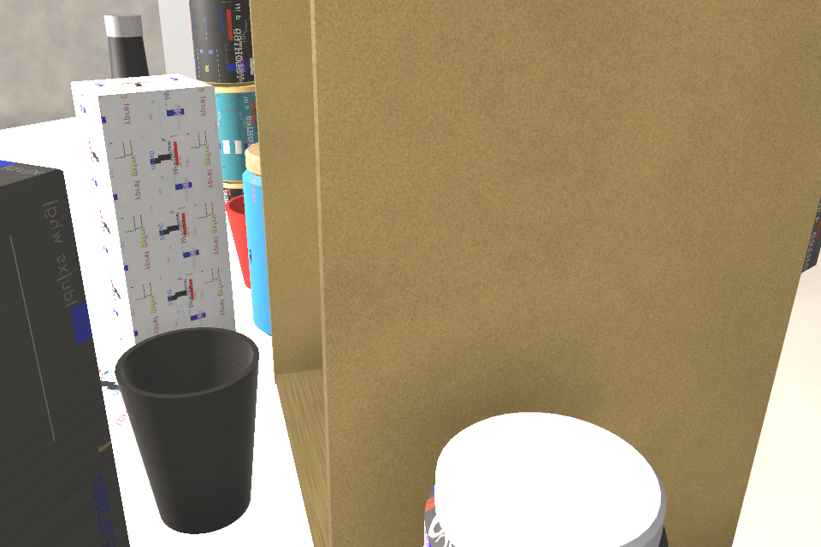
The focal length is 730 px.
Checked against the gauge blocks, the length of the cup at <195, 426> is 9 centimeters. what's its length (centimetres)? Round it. 9
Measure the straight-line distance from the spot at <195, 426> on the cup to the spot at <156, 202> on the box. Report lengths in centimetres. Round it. 18
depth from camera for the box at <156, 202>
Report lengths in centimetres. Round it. 43
